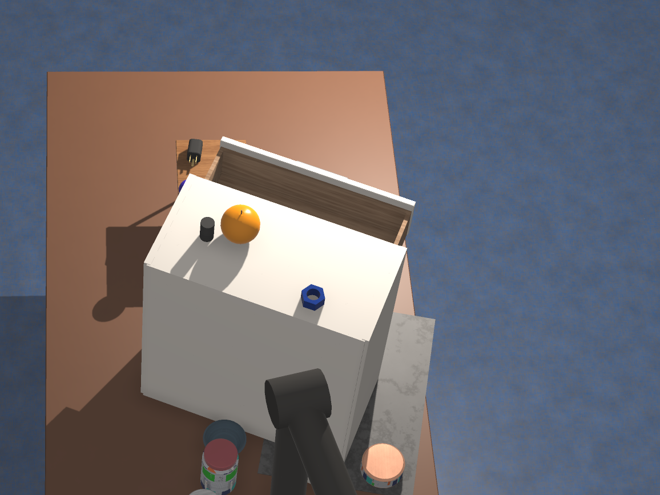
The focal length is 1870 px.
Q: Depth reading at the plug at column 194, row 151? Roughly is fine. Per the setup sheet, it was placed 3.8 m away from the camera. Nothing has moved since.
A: 3.8 m
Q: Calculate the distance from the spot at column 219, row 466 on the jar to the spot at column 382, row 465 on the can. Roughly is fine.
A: 0.3 m
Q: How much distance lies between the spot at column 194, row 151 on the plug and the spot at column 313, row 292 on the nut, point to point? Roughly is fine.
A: 0.6 m
